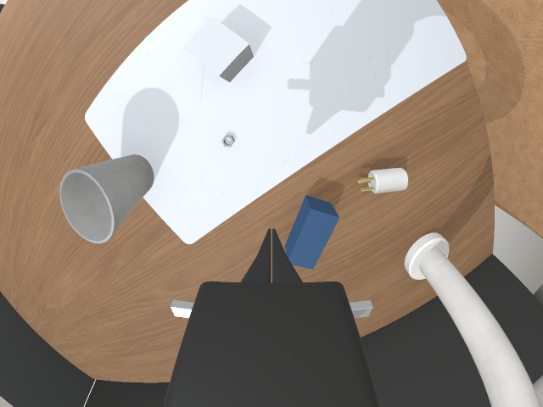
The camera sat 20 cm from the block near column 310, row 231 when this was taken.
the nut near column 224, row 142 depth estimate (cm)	20
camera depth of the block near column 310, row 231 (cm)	20
